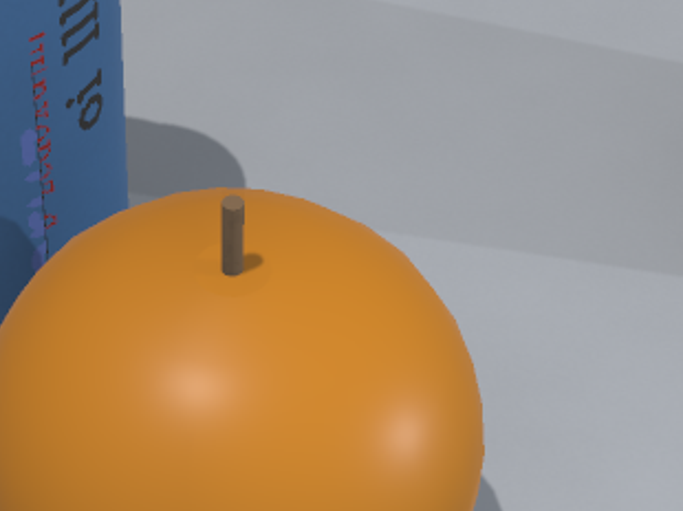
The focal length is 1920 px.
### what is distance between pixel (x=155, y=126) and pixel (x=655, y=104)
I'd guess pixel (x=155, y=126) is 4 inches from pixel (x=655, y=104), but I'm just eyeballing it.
3 inches.

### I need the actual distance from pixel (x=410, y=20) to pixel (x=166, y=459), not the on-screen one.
6 inches.

